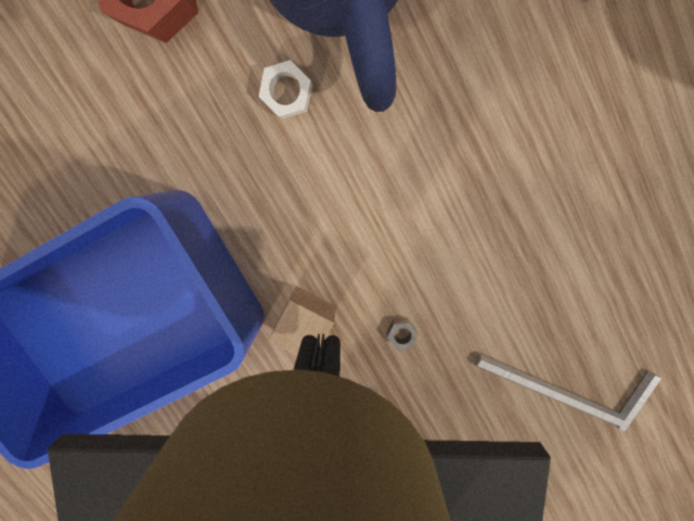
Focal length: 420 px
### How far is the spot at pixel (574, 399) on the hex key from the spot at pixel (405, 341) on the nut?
89 millimeters

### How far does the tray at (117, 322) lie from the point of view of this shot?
204 millimeters

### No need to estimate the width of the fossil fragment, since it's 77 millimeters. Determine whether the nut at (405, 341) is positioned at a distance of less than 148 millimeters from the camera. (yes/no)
no

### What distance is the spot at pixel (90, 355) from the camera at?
208 millimeters

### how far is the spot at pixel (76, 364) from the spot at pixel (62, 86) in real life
131 millimeters

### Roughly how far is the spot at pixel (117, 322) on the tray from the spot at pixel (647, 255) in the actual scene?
254 millimeters

